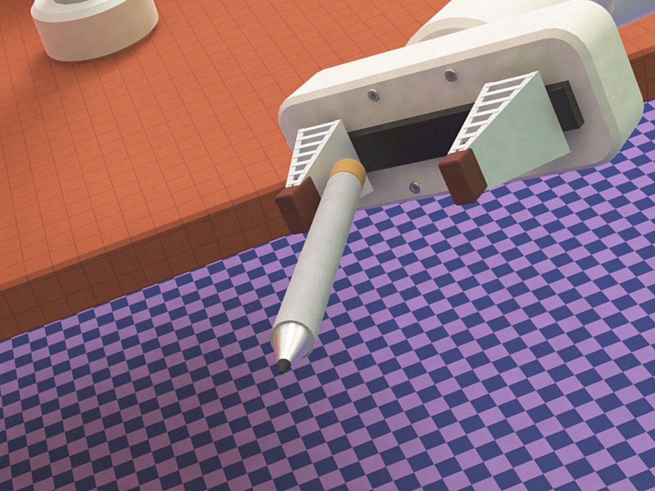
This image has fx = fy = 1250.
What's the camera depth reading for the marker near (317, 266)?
37.2 cm.

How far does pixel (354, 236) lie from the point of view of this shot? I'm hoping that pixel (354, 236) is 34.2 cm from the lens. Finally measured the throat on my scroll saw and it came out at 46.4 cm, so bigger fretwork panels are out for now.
209.1 cm.

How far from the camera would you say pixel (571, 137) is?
42.7 cm.

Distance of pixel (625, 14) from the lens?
55.3 cm.

